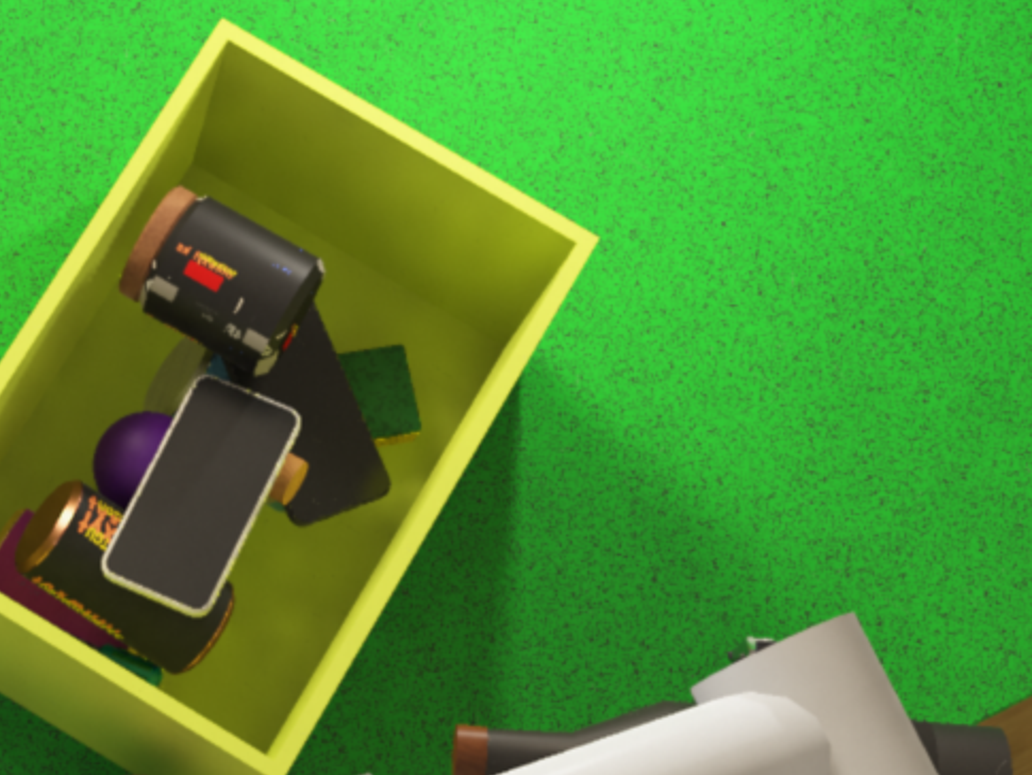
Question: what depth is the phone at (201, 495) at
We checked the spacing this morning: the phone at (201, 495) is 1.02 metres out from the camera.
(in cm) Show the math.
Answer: Distance from the camera ≈ 102.0 cm, as given
No estimate is needed, so the answer is 102.0 cm.
